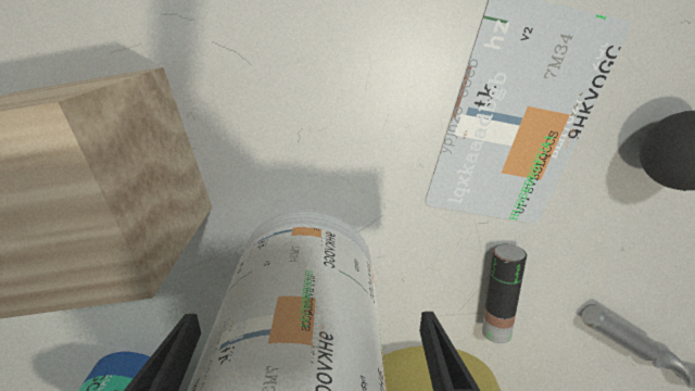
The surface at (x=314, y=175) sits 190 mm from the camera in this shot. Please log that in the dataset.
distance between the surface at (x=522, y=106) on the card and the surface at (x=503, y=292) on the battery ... 96 mm
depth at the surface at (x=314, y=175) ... 190 mm
